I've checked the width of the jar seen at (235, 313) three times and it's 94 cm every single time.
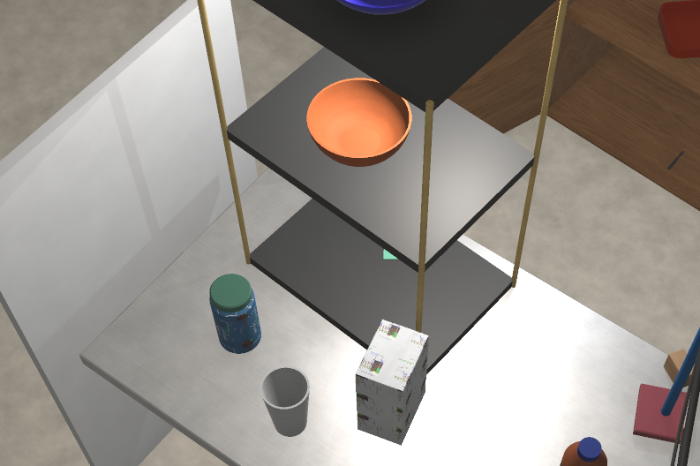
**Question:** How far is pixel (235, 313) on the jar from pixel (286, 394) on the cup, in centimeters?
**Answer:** Approximately 13 cm.

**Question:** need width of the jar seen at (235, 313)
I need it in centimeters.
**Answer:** It looks closer to 6 cm, so I'd double-check that 94 cm.

